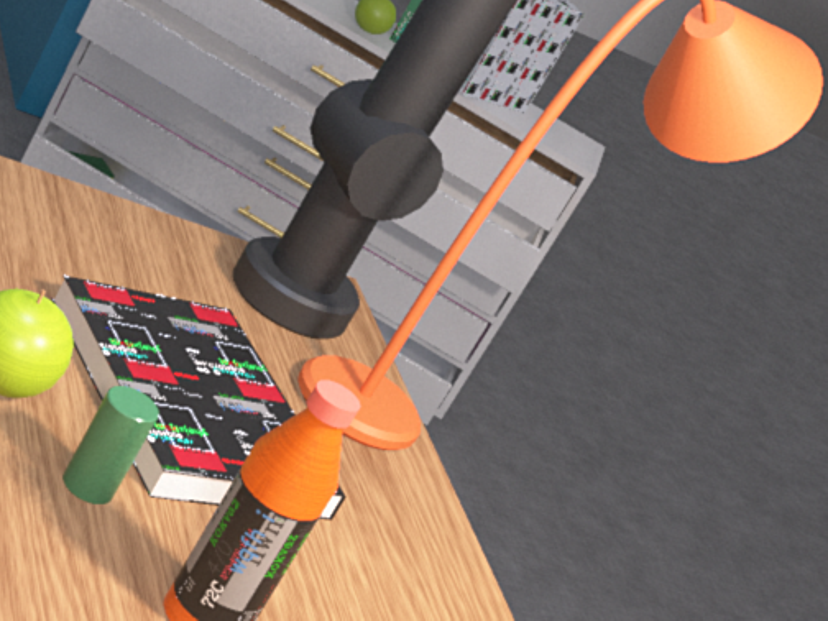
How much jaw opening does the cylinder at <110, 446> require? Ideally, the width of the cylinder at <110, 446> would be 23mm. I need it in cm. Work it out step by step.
Depth ≈ 119.1 cm
Endpoints: (85, 431), (133, 457)
Size in pixels = √((133 − 85)² + (457 − 431)²) = 55 px
Focal length ≈ 1800 px
Physical size = depth × size in pixels / focal length = 119.1 × 55 / 1800 = 3.6 cm
